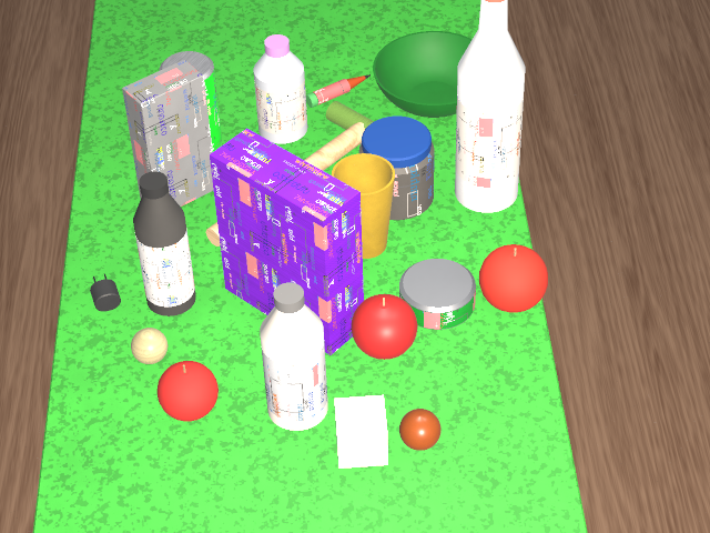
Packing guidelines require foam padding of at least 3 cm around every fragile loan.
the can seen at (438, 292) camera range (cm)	172
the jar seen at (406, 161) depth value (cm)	180
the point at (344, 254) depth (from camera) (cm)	163
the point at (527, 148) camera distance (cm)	321
